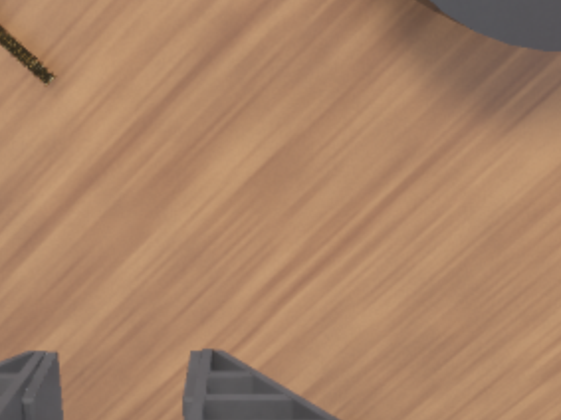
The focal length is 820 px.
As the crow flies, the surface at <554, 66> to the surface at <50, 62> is 15 cm.
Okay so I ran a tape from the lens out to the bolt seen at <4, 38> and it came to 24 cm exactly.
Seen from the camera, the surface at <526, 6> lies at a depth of 20 cm.
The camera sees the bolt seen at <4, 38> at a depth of 24 cm.
